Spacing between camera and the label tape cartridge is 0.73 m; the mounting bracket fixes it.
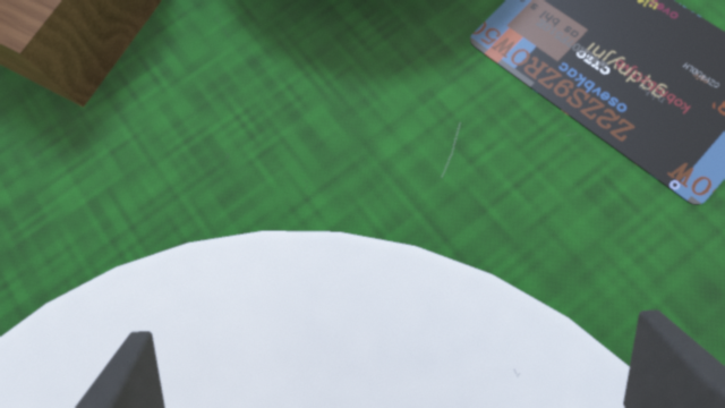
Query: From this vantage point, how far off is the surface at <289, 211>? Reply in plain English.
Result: 0.174 m from the camera.
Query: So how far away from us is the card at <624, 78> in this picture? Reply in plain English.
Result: Roughly 0.176 m from the viewpoint.
